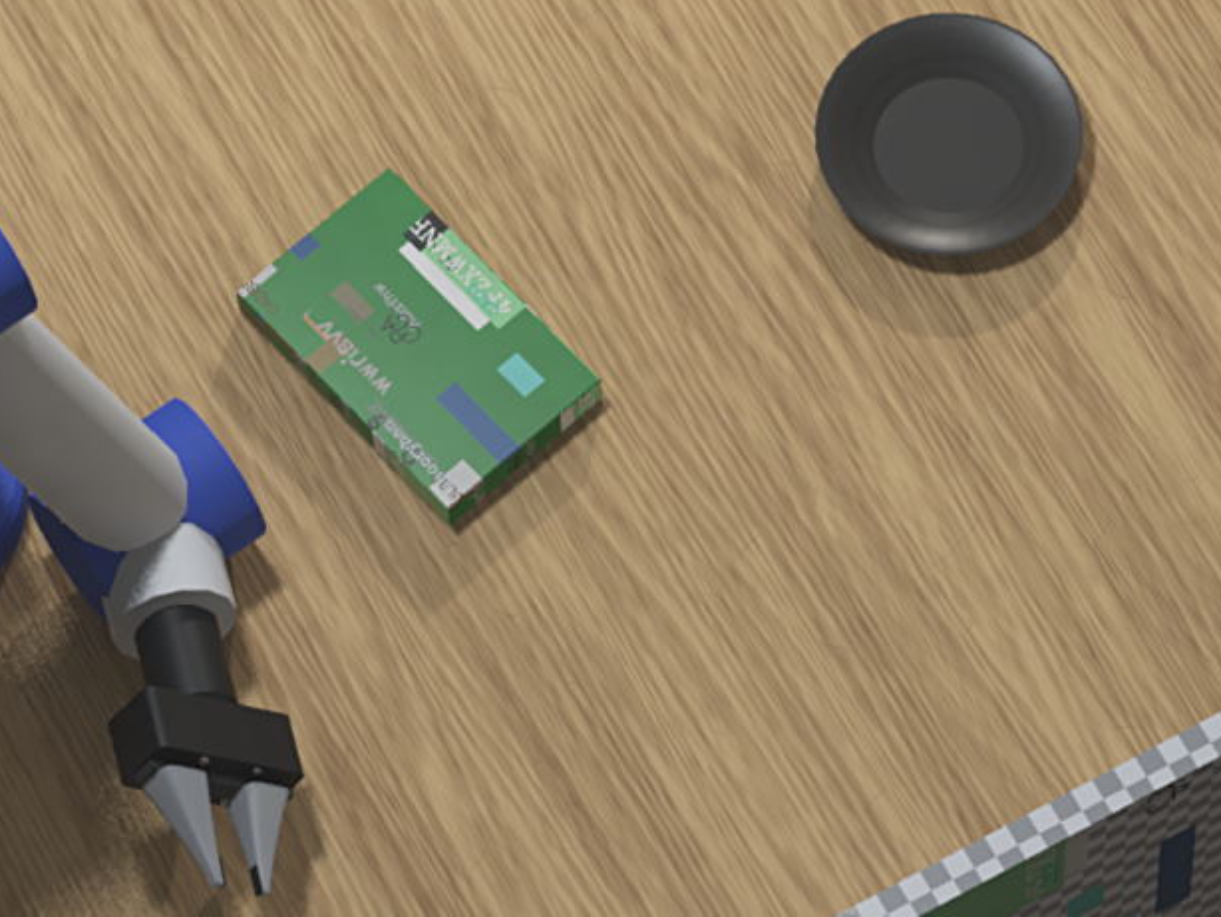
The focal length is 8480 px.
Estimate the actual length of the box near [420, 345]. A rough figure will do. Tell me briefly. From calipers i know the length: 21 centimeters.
It's 21 centimeters long.
